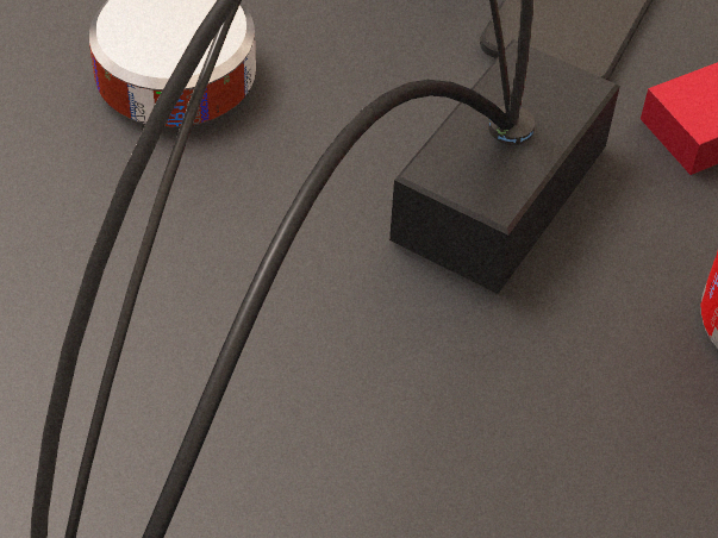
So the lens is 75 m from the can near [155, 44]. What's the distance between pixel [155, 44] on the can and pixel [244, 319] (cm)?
approx. 27.7 cm
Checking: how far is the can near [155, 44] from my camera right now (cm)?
It looks closer to 74.7 cm, so I'd double-check that 75 m.
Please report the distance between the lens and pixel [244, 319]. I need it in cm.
approx. 51.2 cm
